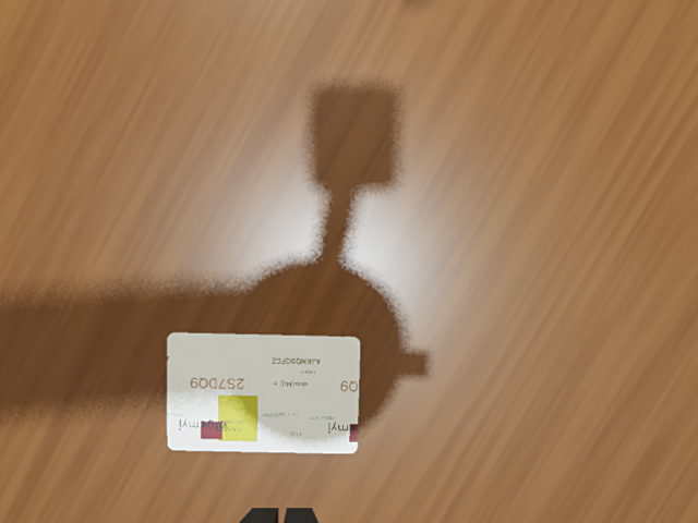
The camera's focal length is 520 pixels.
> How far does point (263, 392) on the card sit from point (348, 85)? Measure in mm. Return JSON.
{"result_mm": 141}
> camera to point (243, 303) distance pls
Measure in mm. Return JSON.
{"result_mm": 230}
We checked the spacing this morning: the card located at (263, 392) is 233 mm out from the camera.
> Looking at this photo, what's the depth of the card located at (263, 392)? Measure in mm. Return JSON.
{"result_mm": 233}
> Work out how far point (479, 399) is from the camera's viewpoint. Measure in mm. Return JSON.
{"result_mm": 235}
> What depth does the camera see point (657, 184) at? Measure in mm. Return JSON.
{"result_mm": 228}
